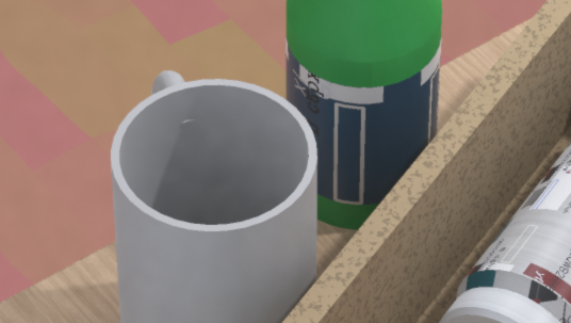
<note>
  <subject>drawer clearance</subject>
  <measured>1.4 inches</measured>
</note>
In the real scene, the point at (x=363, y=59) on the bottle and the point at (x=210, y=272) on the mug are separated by 4.3 inches, point to point.
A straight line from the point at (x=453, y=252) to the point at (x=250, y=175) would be 3.5 inches long.
